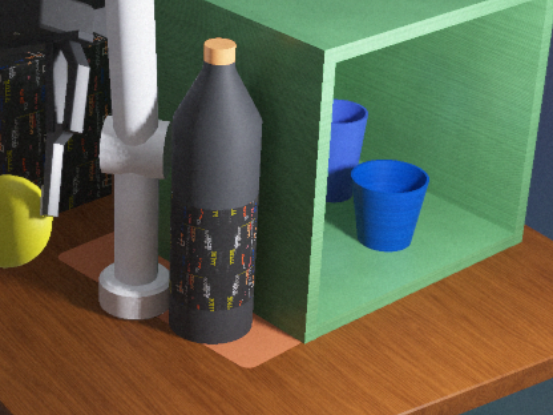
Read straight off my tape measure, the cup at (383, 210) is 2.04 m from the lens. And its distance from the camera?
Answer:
2.04 m
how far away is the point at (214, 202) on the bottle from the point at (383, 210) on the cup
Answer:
0.33 m
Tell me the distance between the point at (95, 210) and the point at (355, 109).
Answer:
0.41 m
